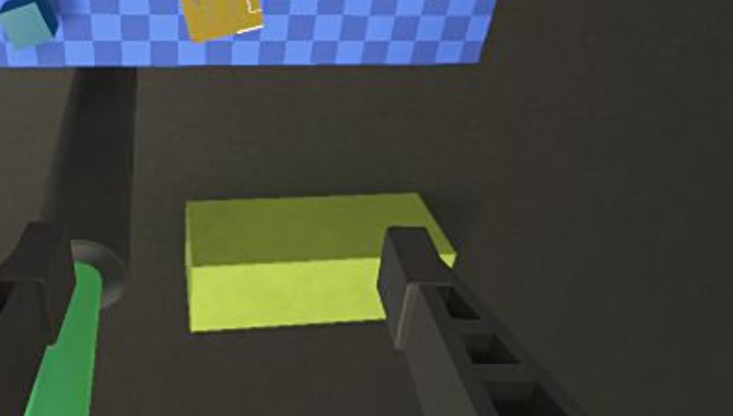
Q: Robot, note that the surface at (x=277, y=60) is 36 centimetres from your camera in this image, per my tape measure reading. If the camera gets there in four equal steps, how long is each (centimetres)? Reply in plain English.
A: Going by the figure you gave, it's 9 centimetres.
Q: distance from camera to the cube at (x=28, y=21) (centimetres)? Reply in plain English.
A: 26.8 centimetres.
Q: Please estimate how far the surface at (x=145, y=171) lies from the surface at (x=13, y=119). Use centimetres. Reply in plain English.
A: I get 30.9 centimetres.
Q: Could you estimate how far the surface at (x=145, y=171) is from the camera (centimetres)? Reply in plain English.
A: 122.3 centimetres.
